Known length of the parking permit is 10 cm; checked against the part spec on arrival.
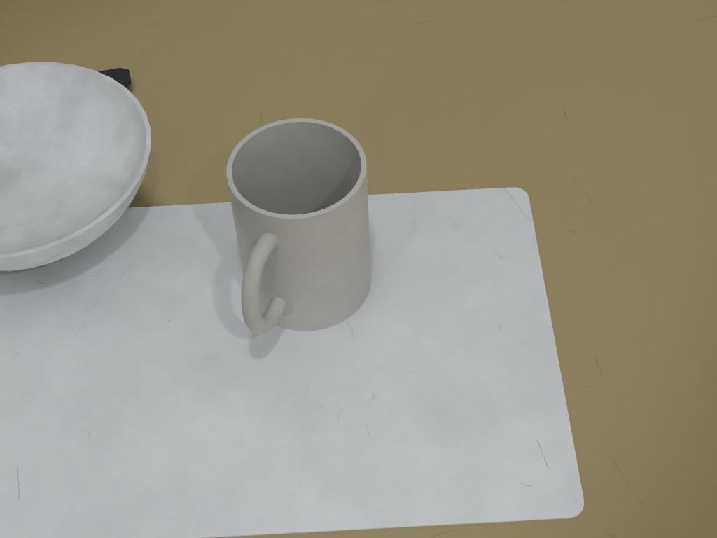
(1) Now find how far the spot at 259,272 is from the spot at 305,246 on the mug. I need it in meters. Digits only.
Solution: 0.033
